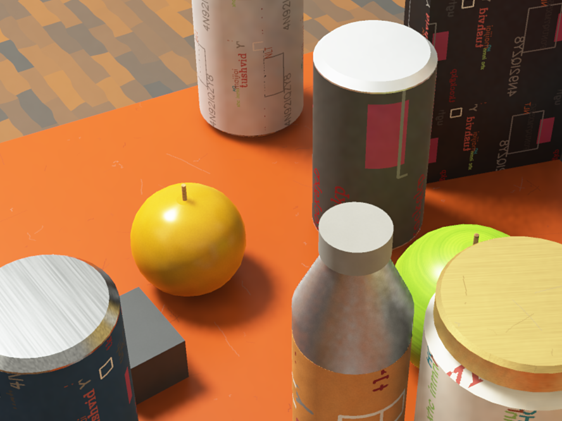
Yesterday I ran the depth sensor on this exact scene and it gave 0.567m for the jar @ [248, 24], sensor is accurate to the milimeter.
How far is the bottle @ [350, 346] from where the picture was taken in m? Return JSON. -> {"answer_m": 0.39}
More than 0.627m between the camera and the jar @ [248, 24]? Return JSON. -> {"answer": false}
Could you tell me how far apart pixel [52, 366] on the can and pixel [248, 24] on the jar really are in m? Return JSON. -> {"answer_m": 0.251}
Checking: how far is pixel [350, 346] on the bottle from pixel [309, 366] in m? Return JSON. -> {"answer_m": 0.024}
